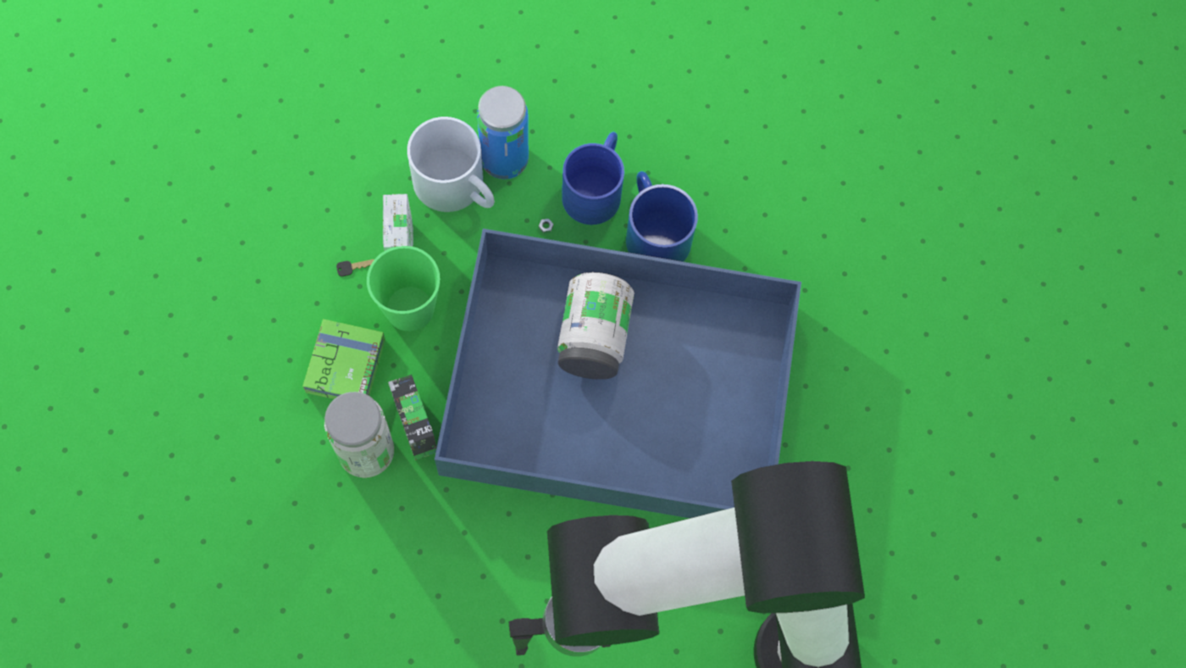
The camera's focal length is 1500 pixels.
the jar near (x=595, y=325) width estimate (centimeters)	8
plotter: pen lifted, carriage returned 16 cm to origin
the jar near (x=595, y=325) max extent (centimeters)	13
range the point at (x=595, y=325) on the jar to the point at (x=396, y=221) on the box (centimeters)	28
